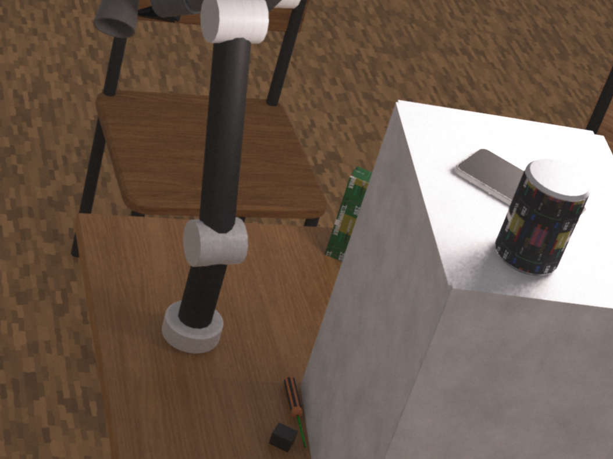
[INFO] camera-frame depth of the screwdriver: 2 metres
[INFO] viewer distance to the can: 1.51 metres
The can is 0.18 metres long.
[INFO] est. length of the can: 0.18 metres
